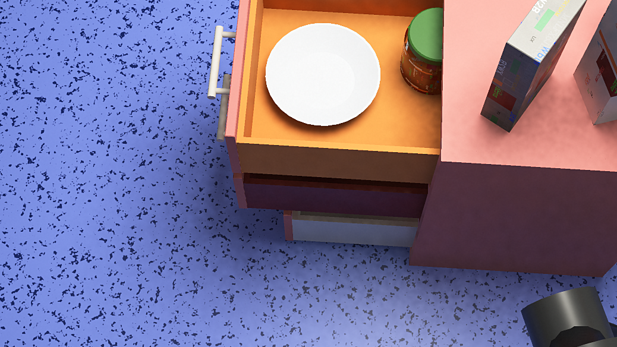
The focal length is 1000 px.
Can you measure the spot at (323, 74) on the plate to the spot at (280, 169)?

approximately 155 mm

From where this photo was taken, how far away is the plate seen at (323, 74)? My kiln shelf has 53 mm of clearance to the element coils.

approximately 1358 mm

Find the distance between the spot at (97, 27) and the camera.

approximately 1731 mm

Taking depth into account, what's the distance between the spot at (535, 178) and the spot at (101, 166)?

approximately 750 mm

